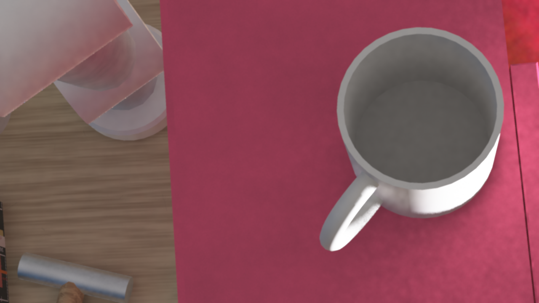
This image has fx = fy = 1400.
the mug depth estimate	72 centimeters
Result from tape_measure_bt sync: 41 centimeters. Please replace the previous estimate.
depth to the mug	41 centimeters
